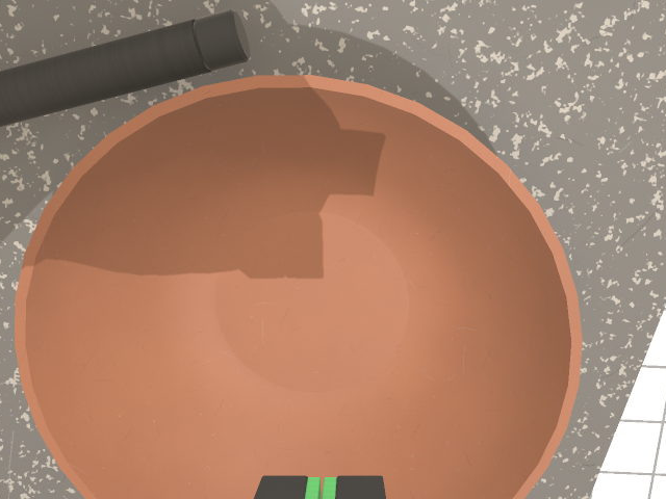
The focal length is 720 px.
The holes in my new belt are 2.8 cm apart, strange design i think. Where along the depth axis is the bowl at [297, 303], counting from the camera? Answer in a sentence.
Seen from the camera, the bowl at [297, 303] lies at a depth of 24.2 cm.
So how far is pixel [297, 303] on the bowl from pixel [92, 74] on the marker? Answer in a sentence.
The Euclidean distance from pixel [297, 303] on the bowl to pixel [92, 74] on the marker measures 9.5 cm.
